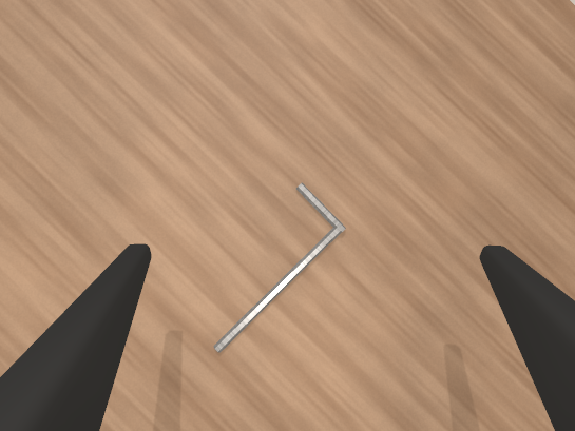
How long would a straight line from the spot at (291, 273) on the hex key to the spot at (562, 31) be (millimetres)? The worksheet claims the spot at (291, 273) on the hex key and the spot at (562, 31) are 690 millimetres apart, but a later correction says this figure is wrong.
167 millimetres
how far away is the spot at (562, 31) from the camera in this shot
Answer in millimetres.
182 millimetres
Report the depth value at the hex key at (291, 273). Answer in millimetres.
155 millimetres
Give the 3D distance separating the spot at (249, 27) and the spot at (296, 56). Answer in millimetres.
24 millimetres
